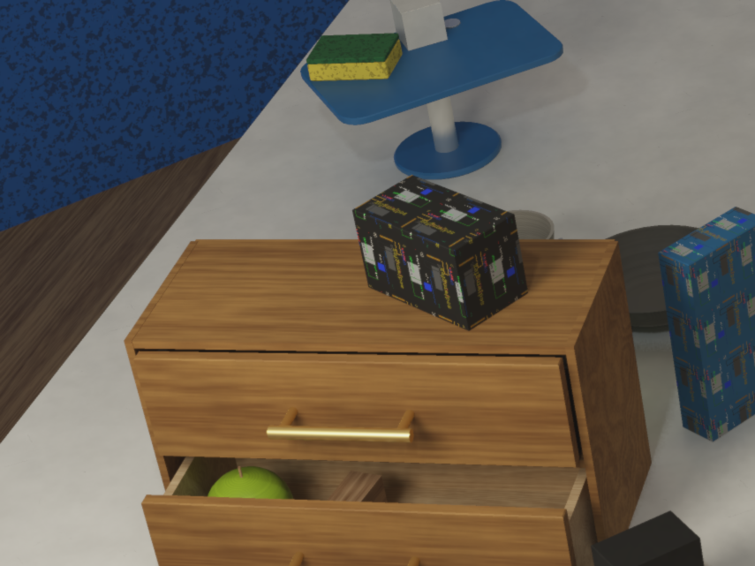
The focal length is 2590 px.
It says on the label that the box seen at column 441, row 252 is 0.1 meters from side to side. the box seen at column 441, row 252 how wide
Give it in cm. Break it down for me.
Real span ≈ 10.0 cm (your figure)
There's nothing to calculate: the width is 10.0 cm.
